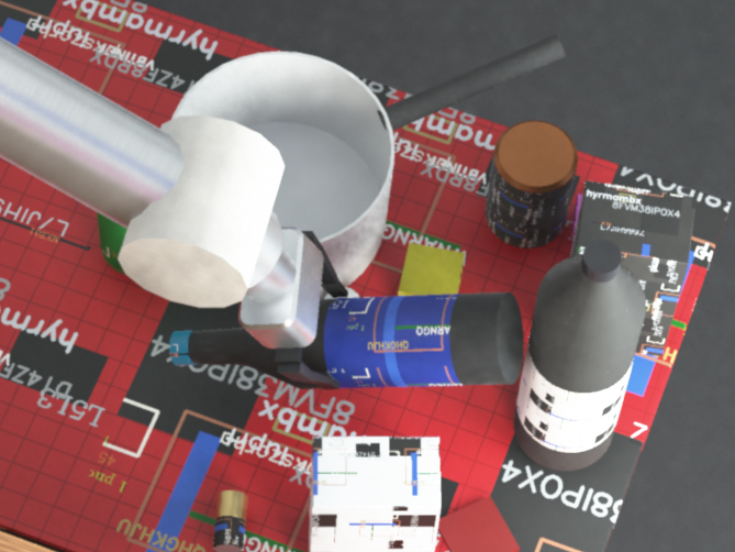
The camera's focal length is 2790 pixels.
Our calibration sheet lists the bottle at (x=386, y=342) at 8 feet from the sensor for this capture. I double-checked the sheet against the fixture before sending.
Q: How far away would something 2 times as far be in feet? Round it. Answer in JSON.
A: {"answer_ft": 16}
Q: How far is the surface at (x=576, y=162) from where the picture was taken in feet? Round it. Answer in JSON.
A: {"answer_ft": 9}
